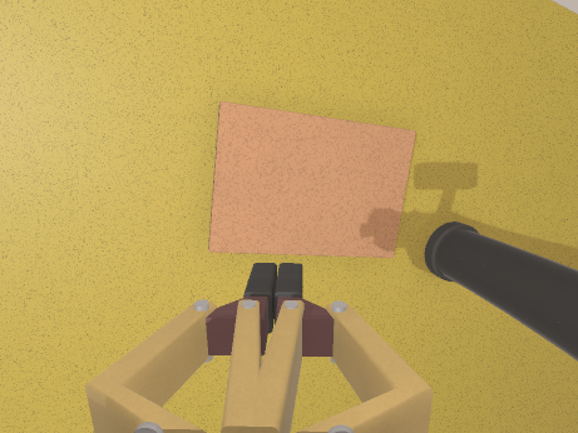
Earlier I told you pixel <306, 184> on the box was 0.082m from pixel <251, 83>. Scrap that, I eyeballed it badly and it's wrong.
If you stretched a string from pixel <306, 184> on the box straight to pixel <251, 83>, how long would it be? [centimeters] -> about 13.6 cm
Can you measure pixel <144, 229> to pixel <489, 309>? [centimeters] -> about 55.3 cm
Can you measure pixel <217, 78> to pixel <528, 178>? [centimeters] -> about 49 cm
